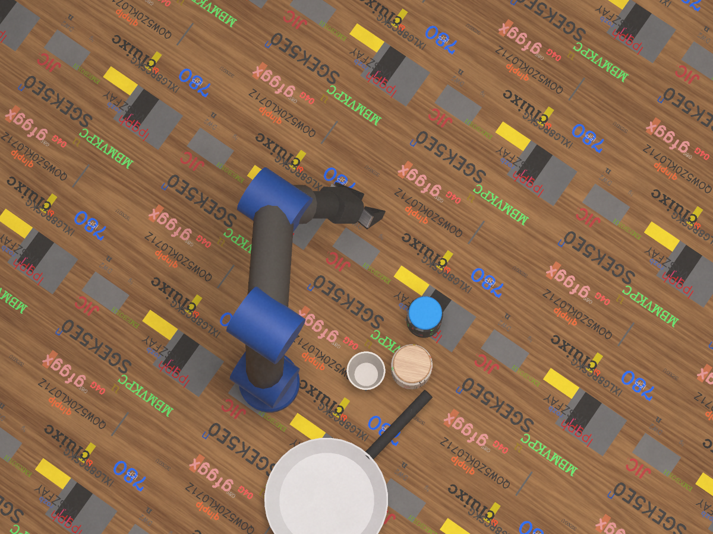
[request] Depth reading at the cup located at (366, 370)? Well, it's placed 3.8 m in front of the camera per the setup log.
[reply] Depth: 3.8 m.
